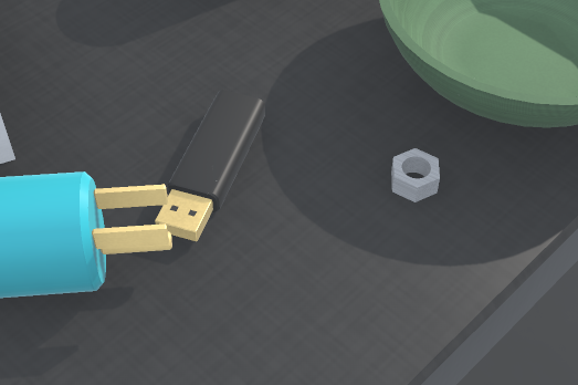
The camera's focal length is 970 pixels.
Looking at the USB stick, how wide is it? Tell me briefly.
Close to 1.6 cm.
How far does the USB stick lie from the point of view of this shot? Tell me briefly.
Depth: 27.1 cm.
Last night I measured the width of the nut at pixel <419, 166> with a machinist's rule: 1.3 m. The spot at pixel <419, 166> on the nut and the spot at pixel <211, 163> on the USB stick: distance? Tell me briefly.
Close to 5.9 cm.
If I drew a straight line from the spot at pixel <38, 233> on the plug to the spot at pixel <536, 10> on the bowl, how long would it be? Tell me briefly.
Roughly 18.2 cm in a straight line.
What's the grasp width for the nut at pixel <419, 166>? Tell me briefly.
It looks closer to 1.3 cm, so I'd double-check that 1.3 m.
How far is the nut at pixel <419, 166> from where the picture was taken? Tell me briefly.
About 27.9 cm.
